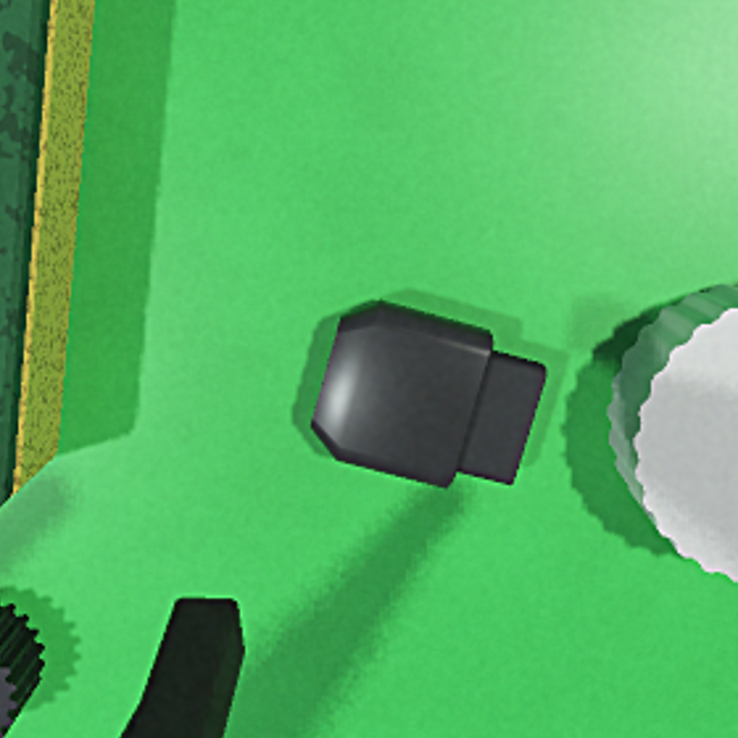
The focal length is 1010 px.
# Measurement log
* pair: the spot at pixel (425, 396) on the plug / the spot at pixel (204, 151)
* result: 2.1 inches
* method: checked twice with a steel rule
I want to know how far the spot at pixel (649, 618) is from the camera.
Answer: The camera is 7.2 inches from the spot at pixel (649, 618).
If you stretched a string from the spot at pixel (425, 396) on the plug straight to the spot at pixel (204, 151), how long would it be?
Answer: I'll go with the given 2.1 inches.
